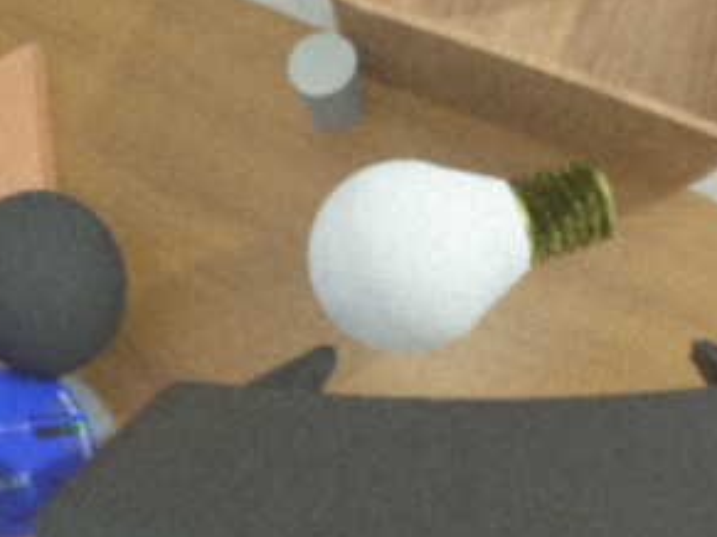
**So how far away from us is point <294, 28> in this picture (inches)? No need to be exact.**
8 inches

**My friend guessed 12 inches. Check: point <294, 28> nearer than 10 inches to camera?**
yes

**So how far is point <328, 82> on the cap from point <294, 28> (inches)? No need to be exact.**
2 inches

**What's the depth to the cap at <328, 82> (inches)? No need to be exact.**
7 inches

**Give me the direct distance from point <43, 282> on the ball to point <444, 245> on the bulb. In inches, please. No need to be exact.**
4 inches

